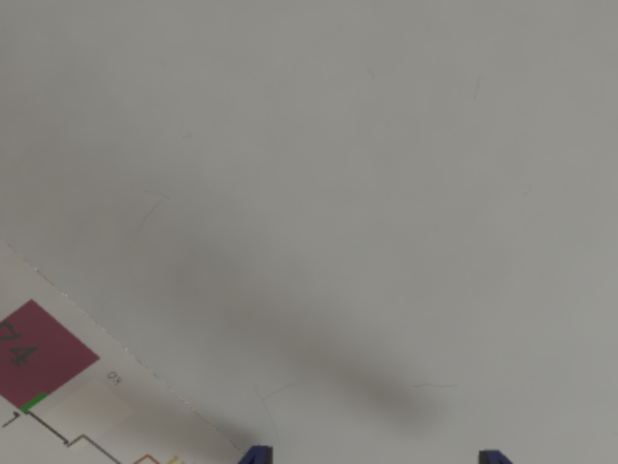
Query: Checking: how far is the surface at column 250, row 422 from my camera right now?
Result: roughly 17.5 cm
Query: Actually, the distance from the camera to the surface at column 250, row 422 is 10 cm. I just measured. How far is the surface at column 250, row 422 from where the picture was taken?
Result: 10 cm
